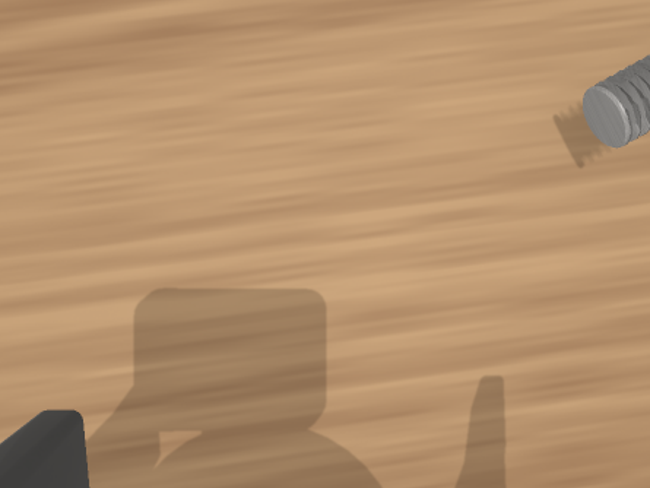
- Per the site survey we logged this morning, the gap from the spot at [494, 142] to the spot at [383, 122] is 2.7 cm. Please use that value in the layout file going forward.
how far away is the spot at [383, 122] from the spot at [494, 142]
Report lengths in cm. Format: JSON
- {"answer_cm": 2.7}
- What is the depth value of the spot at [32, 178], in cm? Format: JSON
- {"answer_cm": 15.2}
